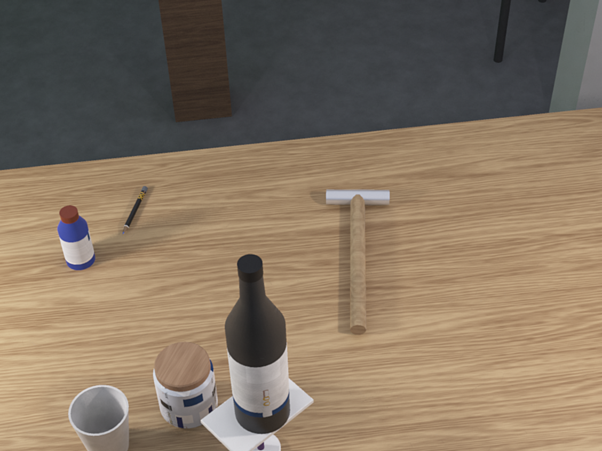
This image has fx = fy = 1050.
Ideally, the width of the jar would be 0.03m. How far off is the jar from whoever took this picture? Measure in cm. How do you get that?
Physical size ≈ 8.4 cm
Edges: (156, 389), (214, 380)
Size in pixels = √((214 - 156)² + (389 - 380)²) = 59 px
Distance = focal length × physical size / size in pixels = 1050 × 8.4 / 59 = 149.5 cm
